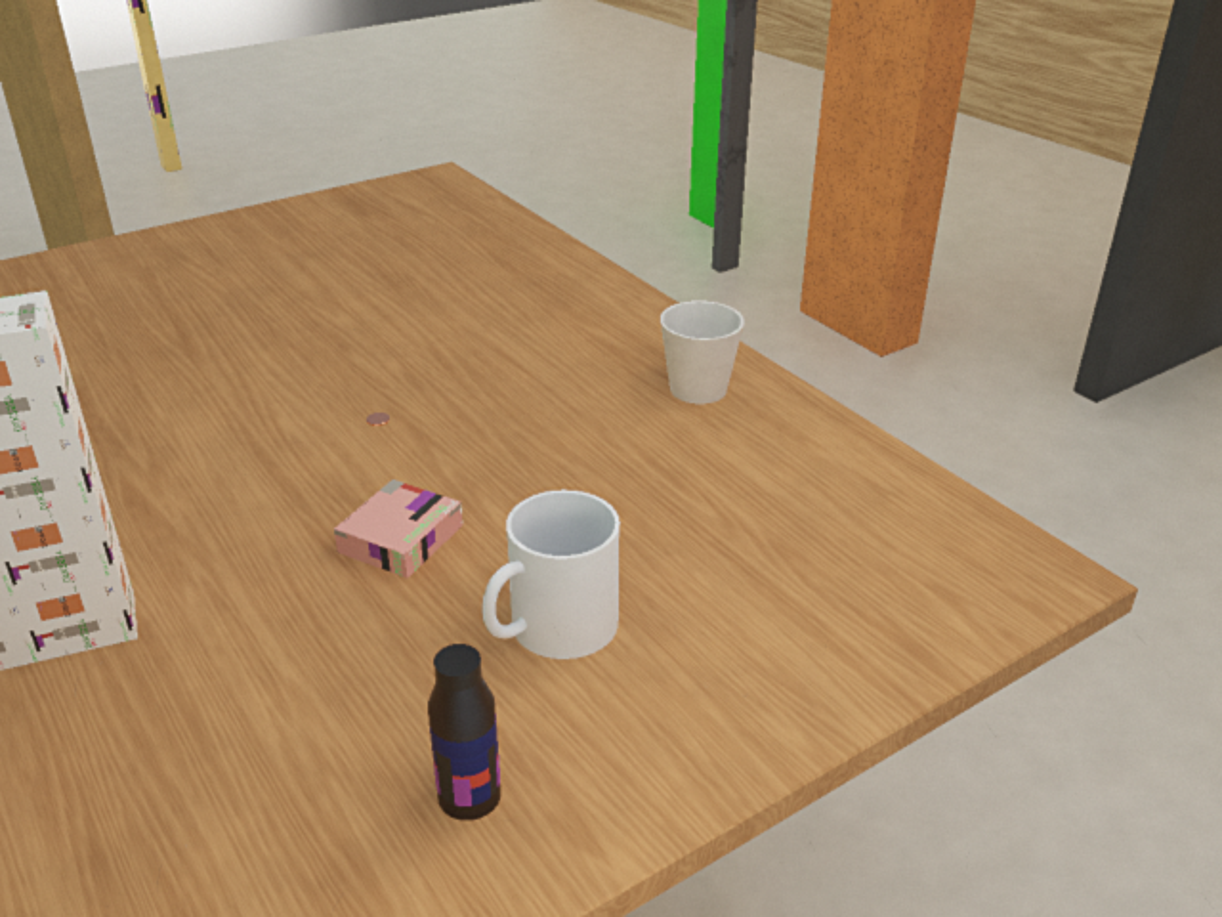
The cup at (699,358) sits 122 centimeters from the camera.
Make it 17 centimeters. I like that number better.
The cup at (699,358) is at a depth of 122 centimeters.
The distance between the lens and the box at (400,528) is 103 centimeters.
